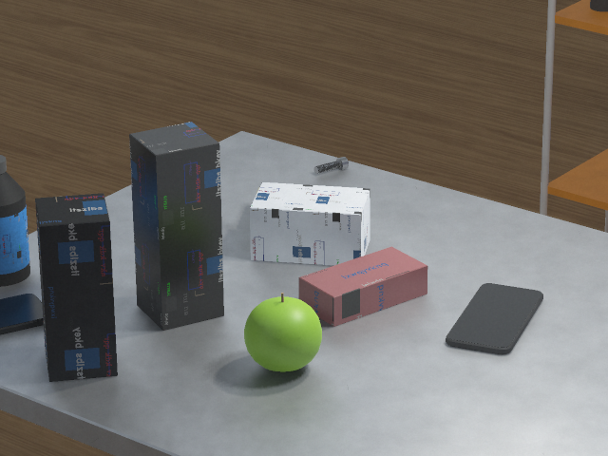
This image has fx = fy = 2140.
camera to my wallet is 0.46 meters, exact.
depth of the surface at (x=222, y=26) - 5.43 meters
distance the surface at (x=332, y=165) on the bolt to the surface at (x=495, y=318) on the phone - 0.45 meters
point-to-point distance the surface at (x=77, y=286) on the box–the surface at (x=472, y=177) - 2.46 meters
